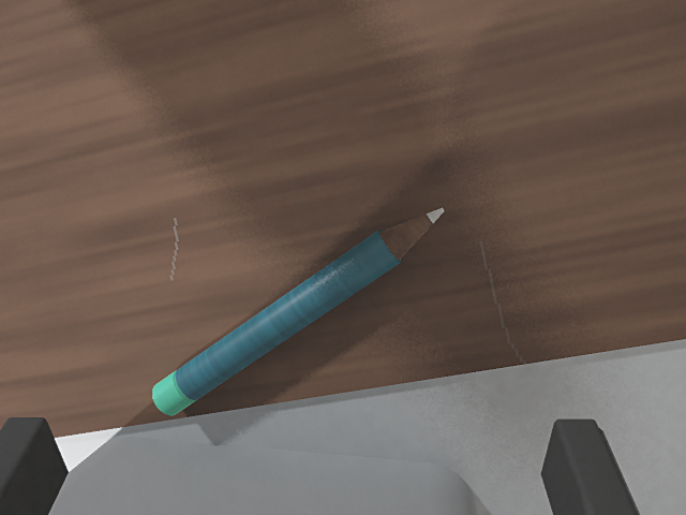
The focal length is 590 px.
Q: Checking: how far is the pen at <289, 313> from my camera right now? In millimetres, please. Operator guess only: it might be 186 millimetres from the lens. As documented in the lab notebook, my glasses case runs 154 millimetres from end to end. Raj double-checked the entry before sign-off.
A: 152
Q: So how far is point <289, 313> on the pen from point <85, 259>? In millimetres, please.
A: 64
